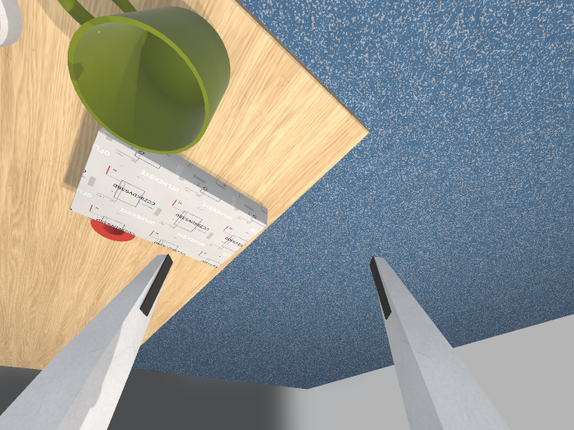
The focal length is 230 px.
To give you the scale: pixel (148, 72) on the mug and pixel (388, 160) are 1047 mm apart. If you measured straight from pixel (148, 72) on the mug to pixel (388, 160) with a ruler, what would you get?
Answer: I'll go with the given 1047 mm.
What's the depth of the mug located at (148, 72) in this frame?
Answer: The camera is 220 mm from the mug located at (148, 72).
